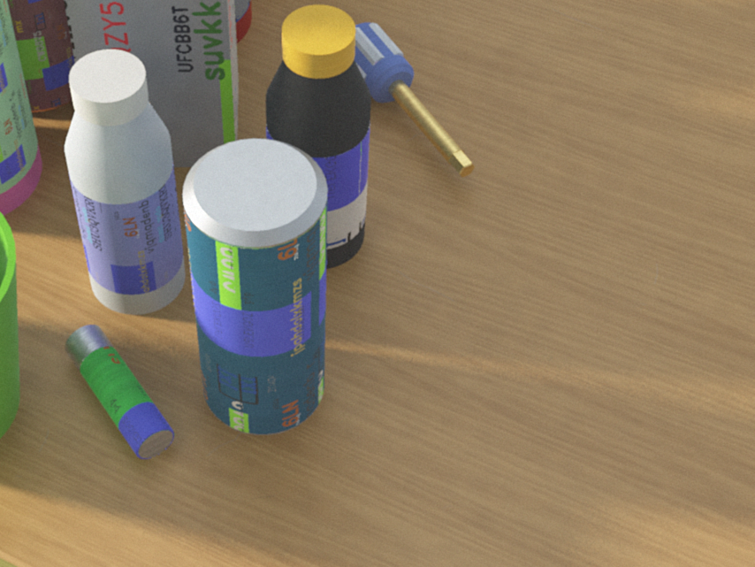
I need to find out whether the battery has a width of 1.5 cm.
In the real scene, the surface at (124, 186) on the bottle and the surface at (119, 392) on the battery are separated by 8.8 cm, point to point.
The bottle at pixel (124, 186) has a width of 4.3 cm.
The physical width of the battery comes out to 1.7 cm.
